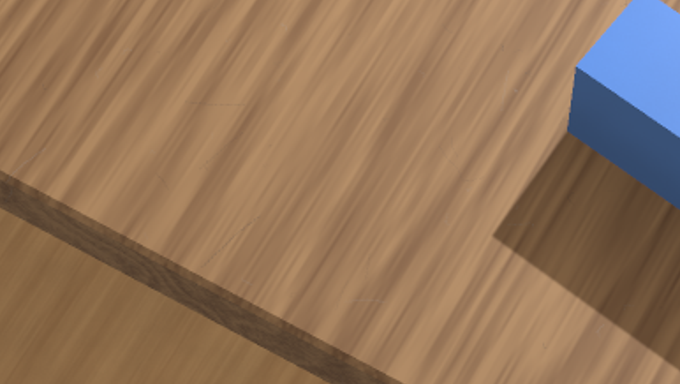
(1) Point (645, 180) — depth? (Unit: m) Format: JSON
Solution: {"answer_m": 0.742}
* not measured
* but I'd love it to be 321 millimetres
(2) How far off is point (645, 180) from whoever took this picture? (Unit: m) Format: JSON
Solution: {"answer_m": 0.742}
